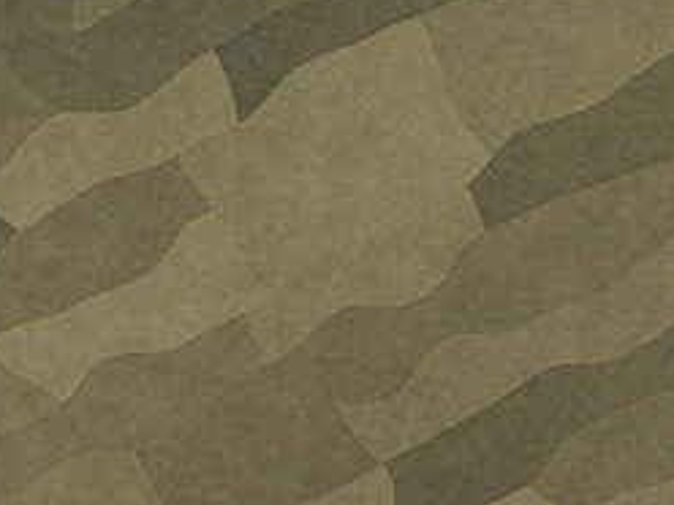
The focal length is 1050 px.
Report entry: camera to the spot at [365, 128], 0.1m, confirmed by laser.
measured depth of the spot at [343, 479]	0.11m
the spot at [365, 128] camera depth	0.1m
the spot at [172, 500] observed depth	0.1m
